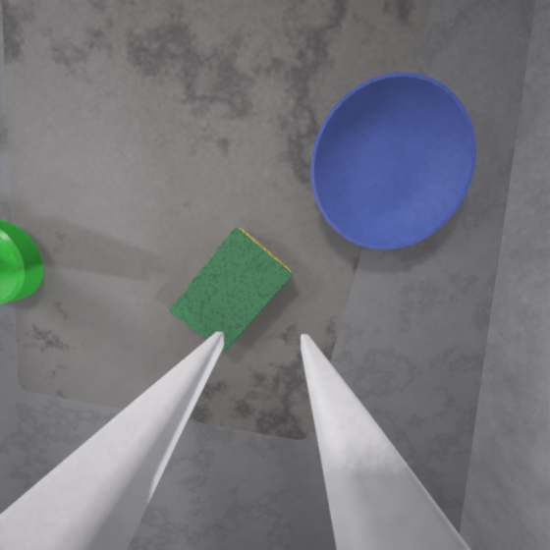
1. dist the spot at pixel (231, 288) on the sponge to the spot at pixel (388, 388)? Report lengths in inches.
About 8.9 inches, straight-line.
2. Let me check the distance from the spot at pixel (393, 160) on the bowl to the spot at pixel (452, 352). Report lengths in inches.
Roughly 8.9 inches.
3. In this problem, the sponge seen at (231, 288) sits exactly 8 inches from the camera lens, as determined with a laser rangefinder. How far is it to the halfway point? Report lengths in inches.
That would be 4 inches.
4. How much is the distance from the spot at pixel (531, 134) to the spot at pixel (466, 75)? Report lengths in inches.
Straight line: 13.3 inches.
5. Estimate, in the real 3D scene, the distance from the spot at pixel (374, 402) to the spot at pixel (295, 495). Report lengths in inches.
Straight line: 7 inches.
